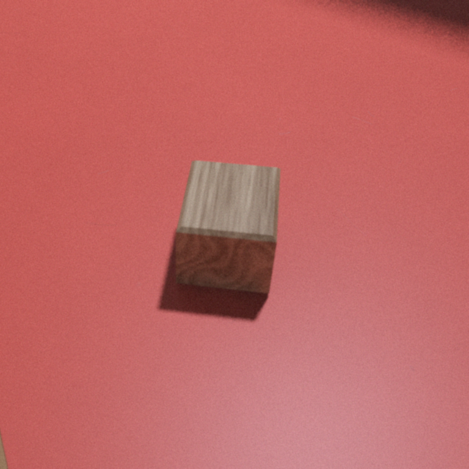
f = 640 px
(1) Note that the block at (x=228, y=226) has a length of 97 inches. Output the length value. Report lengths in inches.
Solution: 97 inches can't be right. It looks like about 1.7 inches.
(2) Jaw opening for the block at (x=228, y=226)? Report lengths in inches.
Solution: 1.2 inches
